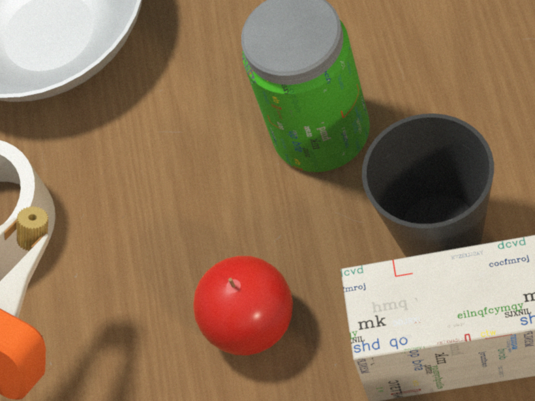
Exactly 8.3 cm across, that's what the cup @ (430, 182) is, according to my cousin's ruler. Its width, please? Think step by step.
Physical size = 8.3 cm (as stated)
Answer: 8.3 cm
